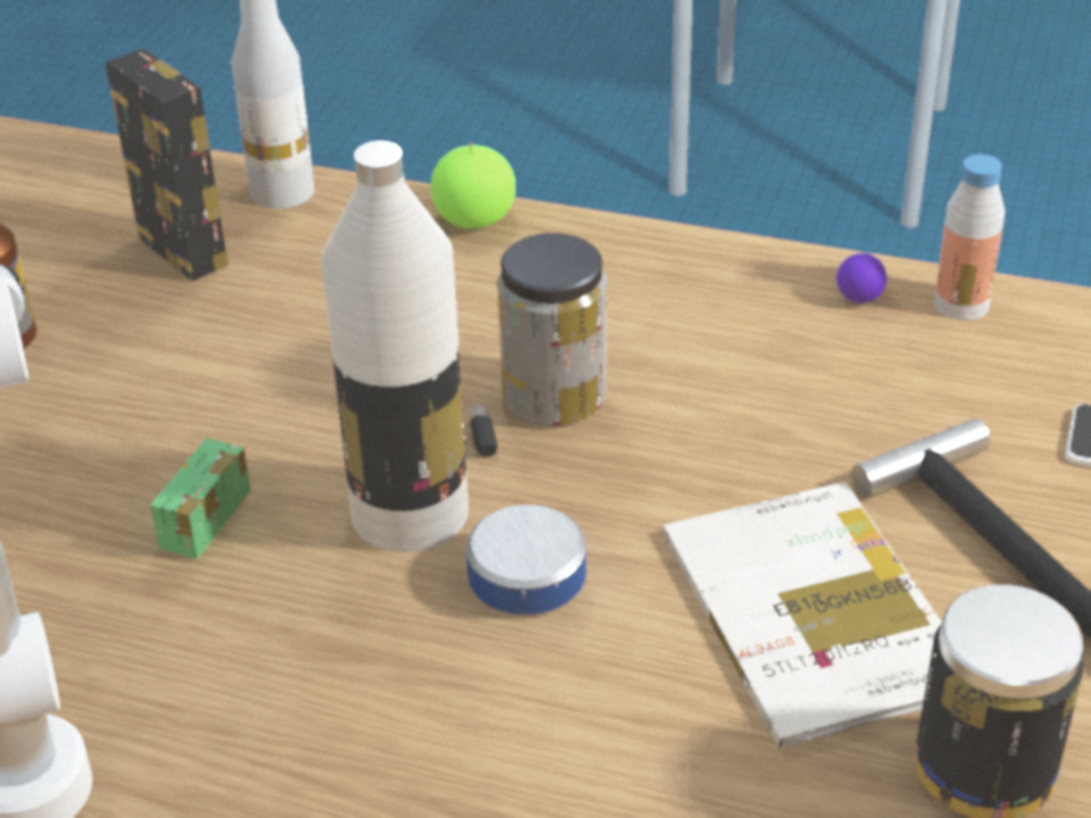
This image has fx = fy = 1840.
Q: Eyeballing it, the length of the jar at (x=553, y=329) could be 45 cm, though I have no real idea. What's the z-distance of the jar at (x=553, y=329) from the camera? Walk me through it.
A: Actual size: about 15.0 cm
Edges: (552, 232), (552, 425)
Apparent size = 425 - 232 = 193 px
Depth = focal length * actual size / apparent size = 1840 * 15.0 / 193 = 143.0 cm
